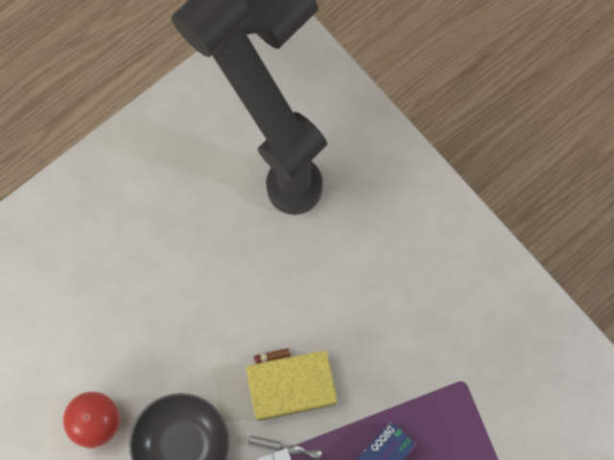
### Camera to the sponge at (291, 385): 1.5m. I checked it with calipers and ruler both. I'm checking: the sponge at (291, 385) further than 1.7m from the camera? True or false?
false

